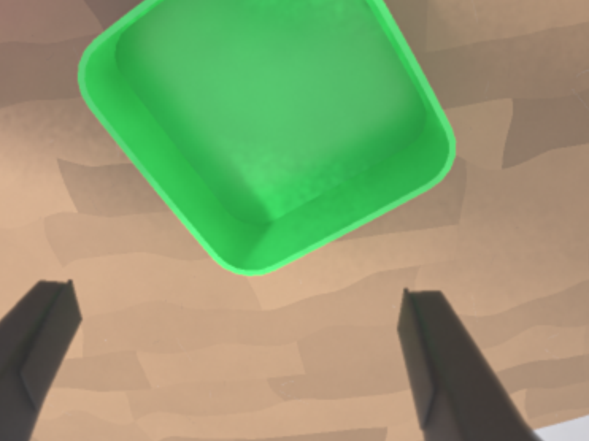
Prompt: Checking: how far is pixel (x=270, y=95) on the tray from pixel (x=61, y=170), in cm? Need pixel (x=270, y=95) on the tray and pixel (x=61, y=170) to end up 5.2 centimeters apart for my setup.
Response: About 11.8 centimeters.

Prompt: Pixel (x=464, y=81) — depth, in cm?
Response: Somewhere near 23 centimeters.

